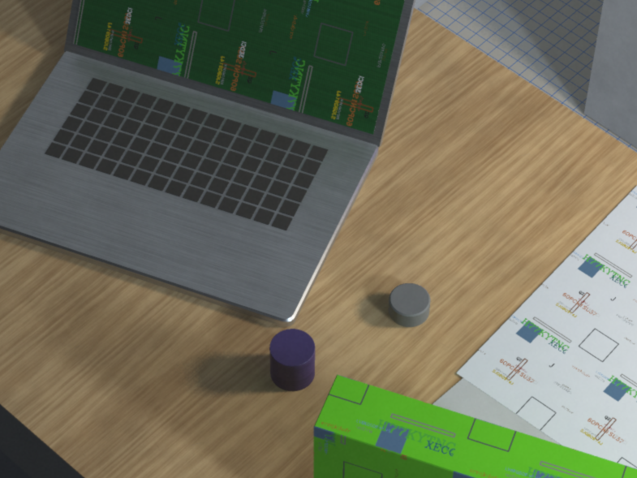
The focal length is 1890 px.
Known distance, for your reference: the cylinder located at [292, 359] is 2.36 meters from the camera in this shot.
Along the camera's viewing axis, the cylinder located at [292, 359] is 2.36 meters out.
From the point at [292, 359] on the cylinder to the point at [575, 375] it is 0.37 meters.
